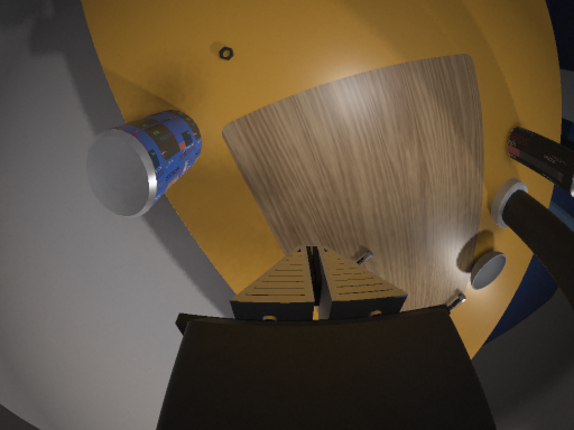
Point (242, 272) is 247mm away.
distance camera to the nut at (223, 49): 131mm
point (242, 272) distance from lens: 247mm
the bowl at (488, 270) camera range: 253mm
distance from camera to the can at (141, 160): 97mm
